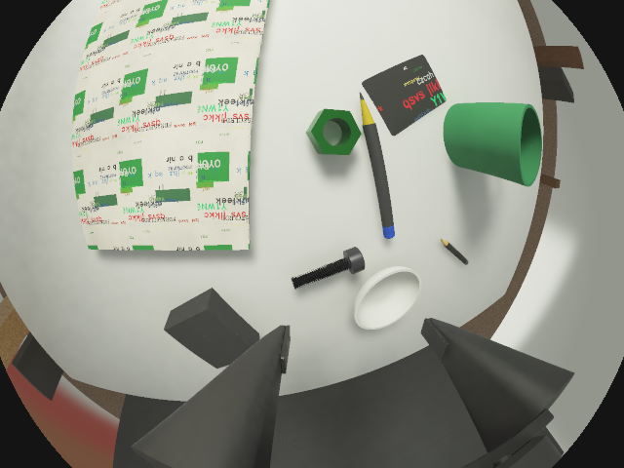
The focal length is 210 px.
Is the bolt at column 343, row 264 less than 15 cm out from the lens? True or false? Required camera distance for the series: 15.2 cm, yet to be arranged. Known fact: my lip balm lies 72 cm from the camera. false
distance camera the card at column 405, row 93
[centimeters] Roughly 14.1 cm.
